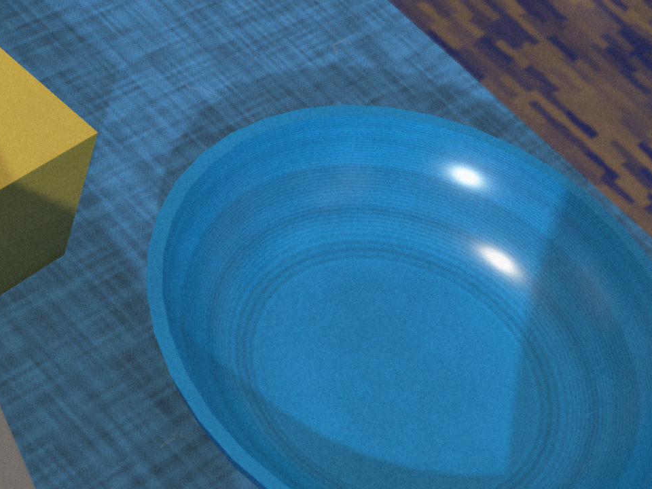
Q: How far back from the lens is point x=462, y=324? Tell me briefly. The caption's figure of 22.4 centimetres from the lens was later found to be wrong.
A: Somewhere near 37.2 centimetres.
